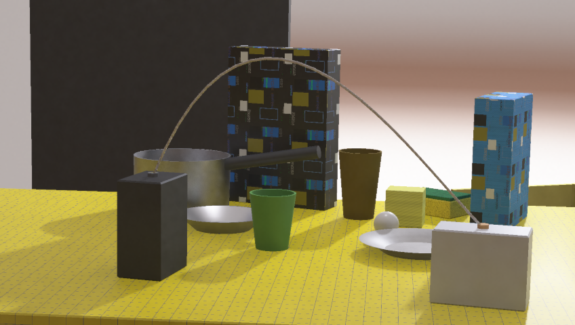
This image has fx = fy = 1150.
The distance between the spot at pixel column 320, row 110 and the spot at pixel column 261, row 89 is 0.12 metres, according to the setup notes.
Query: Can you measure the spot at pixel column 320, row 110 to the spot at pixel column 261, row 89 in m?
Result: 0.12
